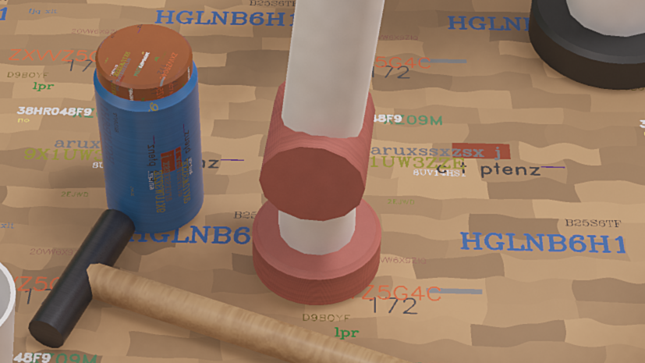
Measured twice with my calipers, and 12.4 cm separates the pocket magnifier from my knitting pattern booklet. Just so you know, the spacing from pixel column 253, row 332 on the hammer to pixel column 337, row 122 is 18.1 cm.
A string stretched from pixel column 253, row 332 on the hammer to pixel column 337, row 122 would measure 18.1 cm.
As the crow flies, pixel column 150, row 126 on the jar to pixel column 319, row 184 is 14.4 cm.
